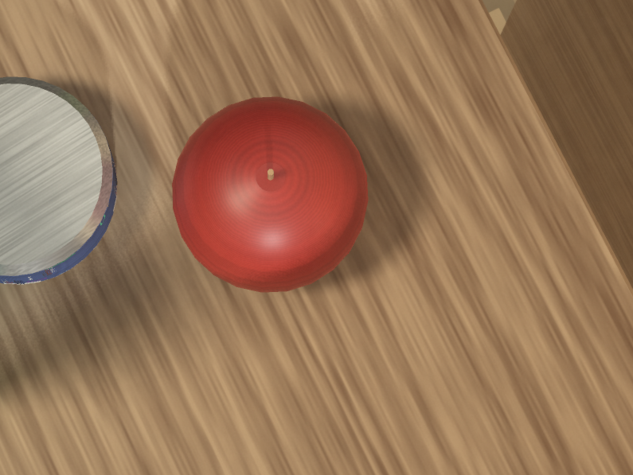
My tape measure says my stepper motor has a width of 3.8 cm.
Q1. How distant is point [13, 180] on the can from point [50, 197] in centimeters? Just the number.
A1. 1.7

